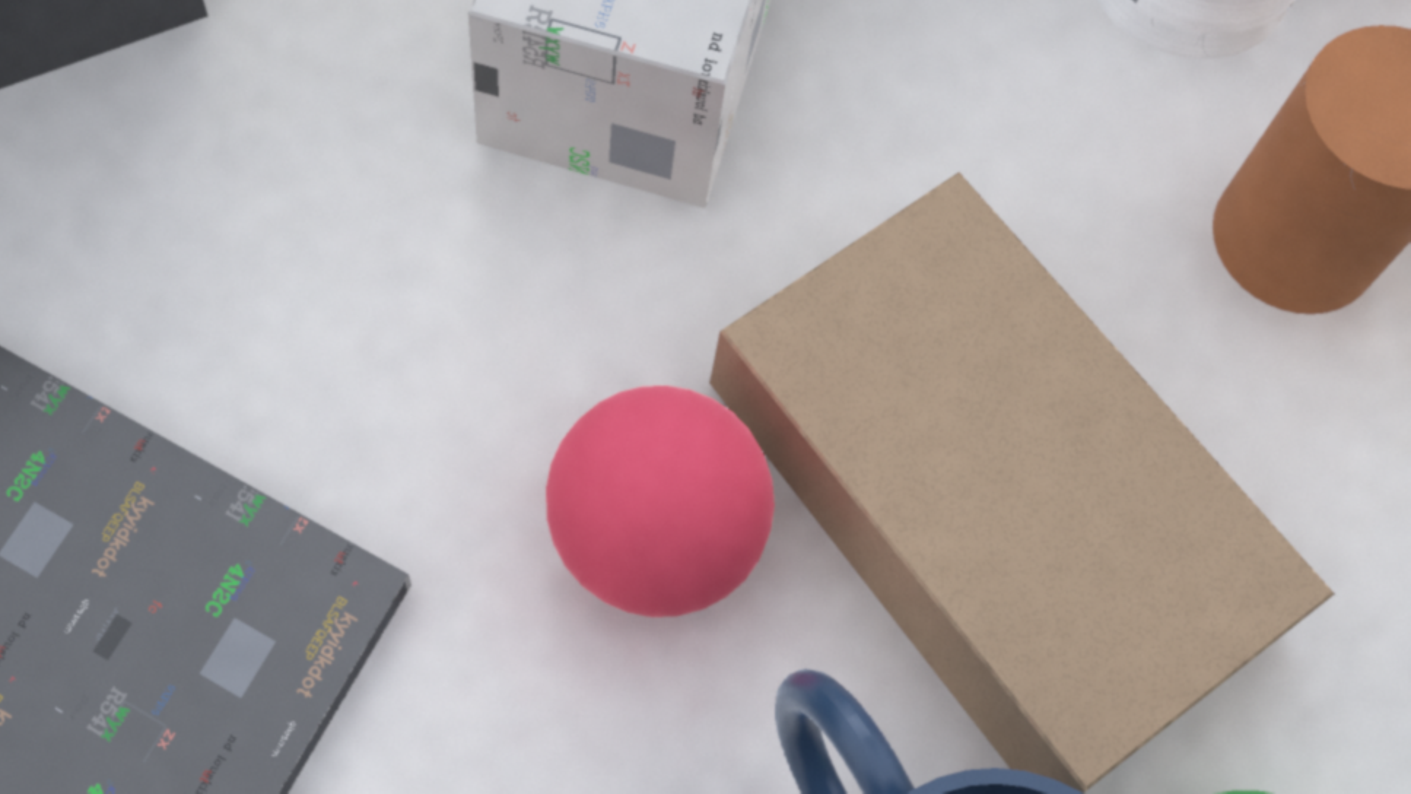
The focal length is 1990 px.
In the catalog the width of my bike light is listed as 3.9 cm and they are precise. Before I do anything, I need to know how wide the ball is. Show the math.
Distance from the camera ≈ 48.2 cm
Endpoints: (546, 501), (774, 501)
Span in the image = 774 − 546 = 228 px
Actual span = distance from the camera × span in the image / focal length = 48.2 × 228 / 1990 = 5.5 cm
